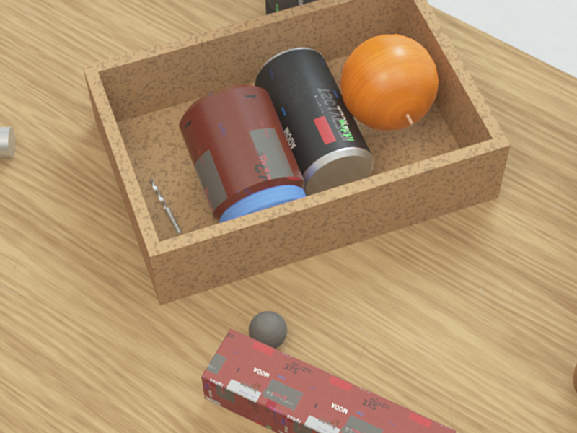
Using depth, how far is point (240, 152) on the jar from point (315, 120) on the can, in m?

0.081

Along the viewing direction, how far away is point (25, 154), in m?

1.08

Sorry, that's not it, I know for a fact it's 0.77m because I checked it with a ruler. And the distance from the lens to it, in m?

0.77

